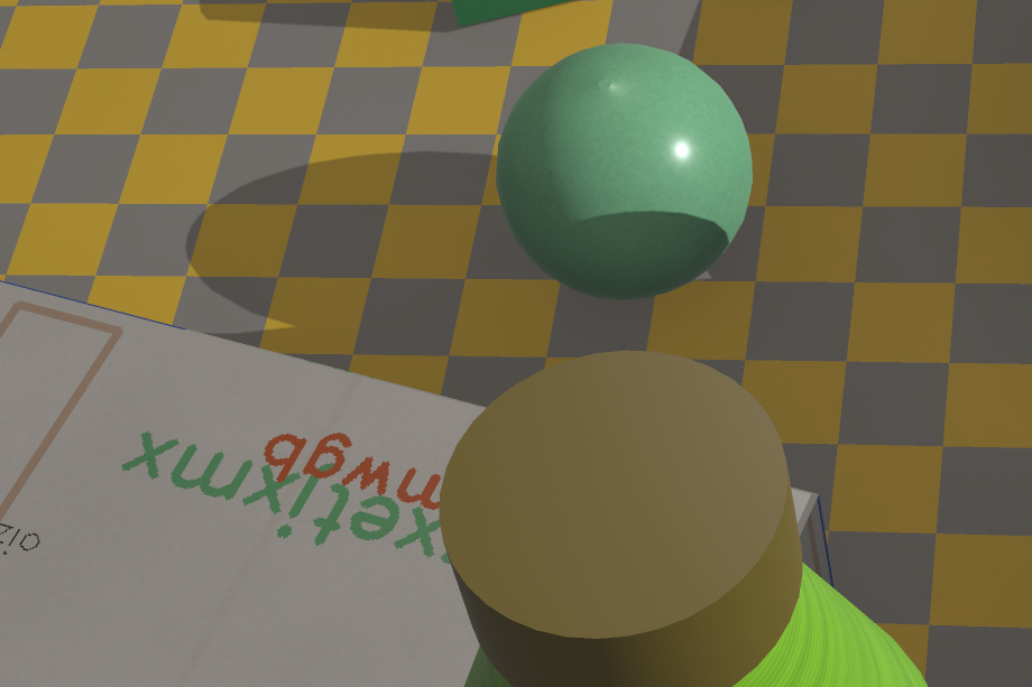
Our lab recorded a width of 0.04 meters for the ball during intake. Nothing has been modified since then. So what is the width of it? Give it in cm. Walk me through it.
Actual size = 4.0 cm, as given
There's nothing to calculate: the width is 4.0 cm.
